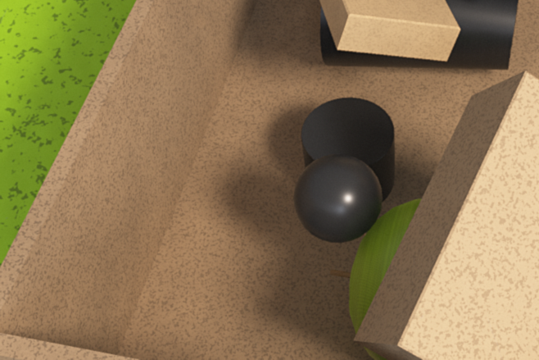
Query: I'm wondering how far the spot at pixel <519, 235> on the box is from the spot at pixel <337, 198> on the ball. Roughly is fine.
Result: Straight line: 9 centimeters.
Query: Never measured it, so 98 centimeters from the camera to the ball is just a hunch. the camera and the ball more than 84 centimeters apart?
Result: no
